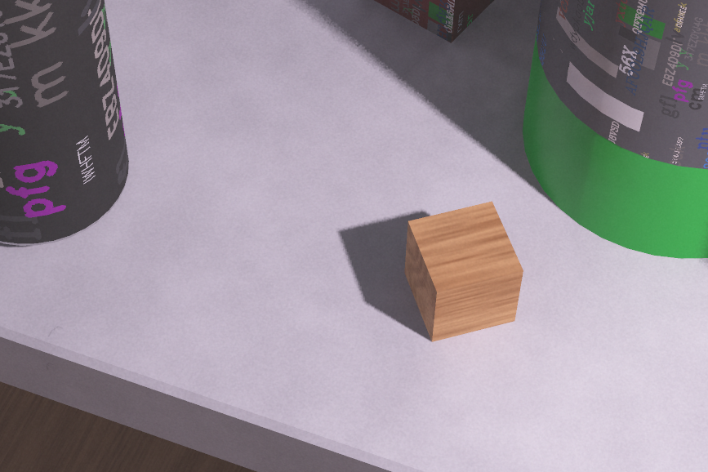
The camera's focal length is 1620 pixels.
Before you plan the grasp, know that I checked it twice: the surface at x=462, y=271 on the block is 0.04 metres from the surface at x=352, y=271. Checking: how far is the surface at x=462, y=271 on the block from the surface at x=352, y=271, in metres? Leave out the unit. 0.04
